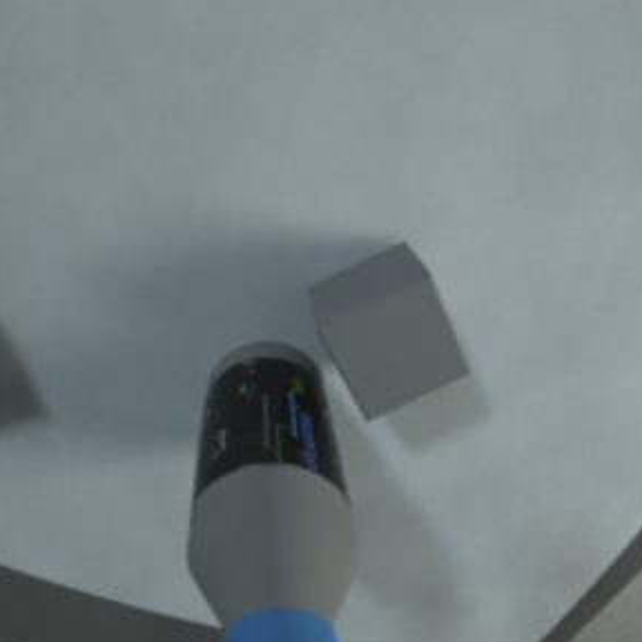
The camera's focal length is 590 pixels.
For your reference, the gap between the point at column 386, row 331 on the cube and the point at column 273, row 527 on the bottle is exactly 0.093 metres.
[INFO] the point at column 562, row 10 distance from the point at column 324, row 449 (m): 0.22
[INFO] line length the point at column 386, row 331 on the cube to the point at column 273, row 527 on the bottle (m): 0.093
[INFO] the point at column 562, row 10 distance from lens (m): 0.228
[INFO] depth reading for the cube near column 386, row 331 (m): 0.23
